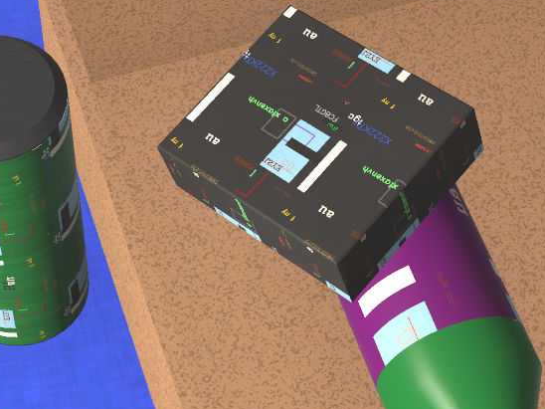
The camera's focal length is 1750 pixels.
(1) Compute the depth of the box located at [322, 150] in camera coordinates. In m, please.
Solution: Somewhere near 0.628 m.
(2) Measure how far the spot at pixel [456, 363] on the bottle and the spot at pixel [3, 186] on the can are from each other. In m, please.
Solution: About 0.168 m, straight-line.
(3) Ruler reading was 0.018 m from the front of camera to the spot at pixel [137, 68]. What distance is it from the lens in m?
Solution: Roughly 0.748 m. The 0.018 m figure must have the wrong number or unit.
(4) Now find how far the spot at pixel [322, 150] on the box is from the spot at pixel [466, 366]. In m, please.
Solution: Approximately 0.091 m.
